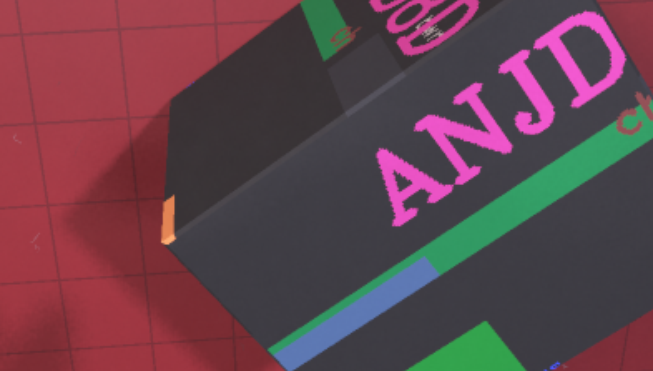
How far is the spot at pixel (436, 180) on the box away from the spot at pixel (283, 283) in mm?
36 mm
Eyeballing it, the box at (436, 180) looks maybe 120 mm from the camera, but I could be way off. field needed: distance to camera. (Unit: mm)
169 mm
